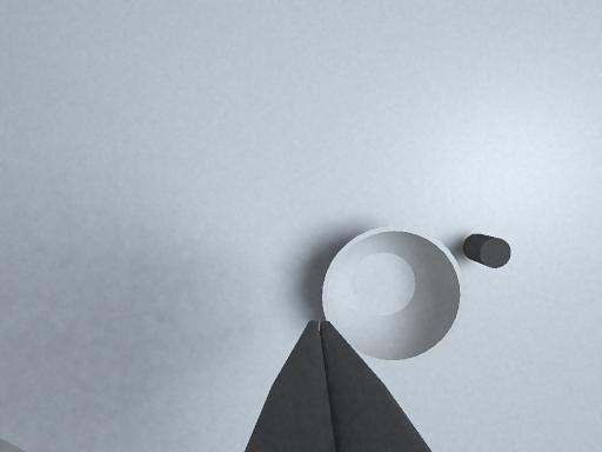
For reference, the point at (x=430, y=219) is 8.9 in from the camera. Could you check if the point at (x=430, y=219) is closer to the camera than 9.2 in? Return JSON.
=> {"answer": true}
